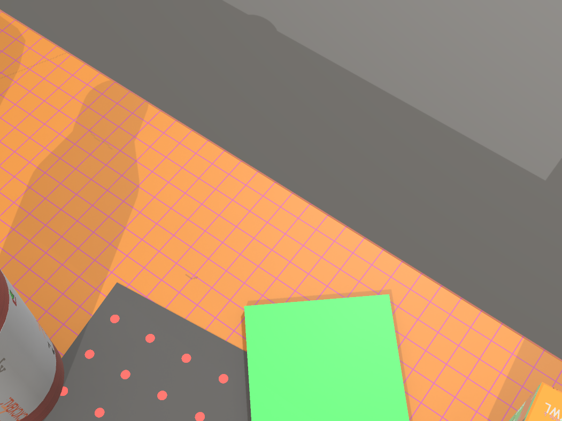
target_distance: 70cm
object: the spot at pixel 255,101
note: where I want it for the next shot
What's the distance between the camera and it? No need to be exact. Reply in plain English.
Its depth is about 94cm.
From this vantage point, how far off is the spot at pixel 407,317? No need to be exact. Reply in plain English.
Maybe 38cm.
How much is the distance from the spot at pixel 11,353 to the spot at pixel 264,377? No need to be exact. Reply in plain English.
I get 11cm.
